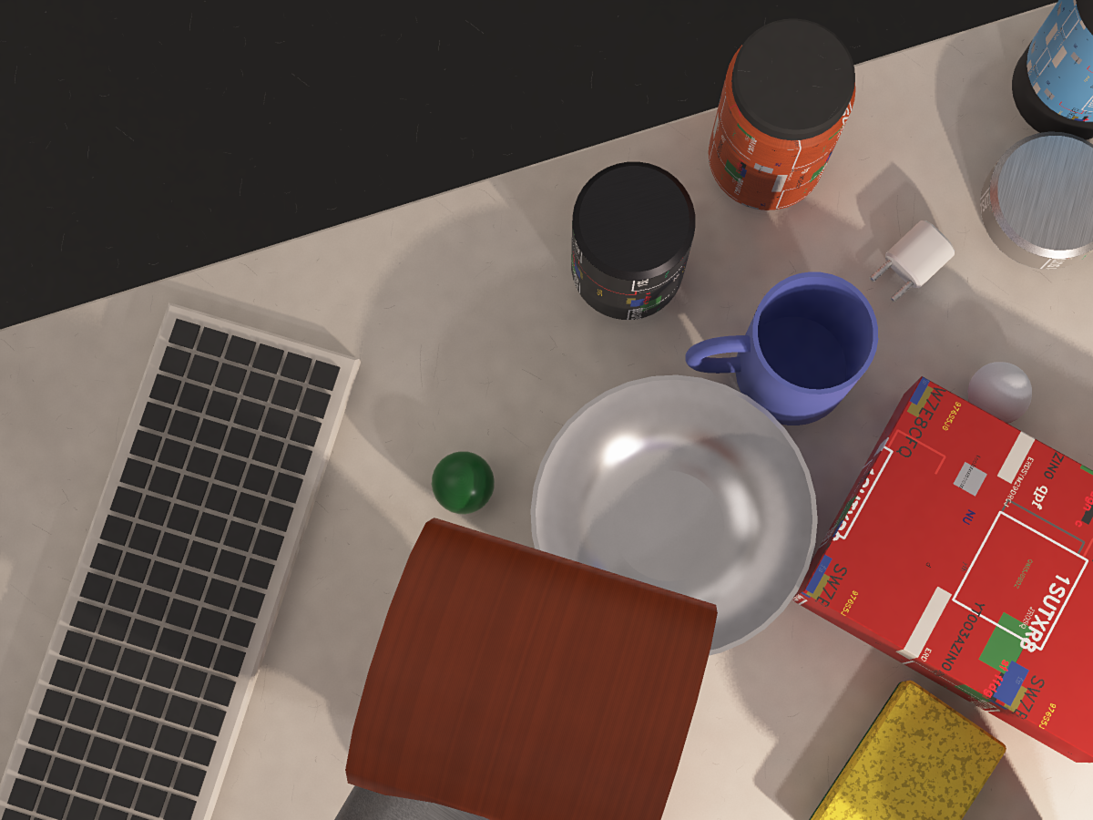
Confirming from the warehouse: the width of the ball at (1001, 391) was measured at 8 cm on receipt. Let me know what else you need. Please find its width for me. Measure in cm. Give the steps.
Real span ≈ 8.0 cm (your figure)
Answer: 8.0 cm
